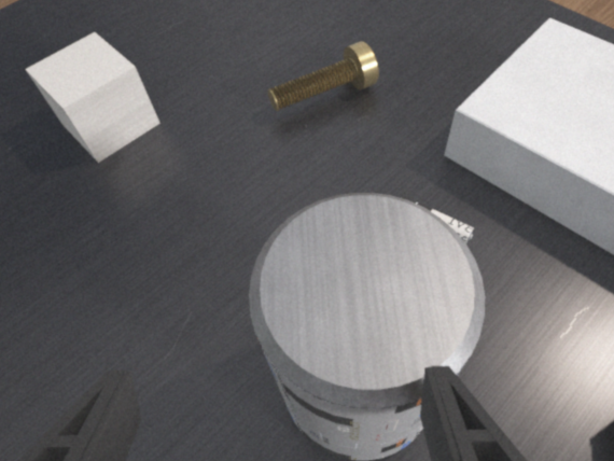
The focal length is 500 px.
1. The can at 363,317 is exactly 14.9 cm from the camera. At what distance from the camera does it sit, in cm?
14.9
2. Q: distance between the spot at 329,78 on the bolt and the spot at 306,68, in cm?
4.2
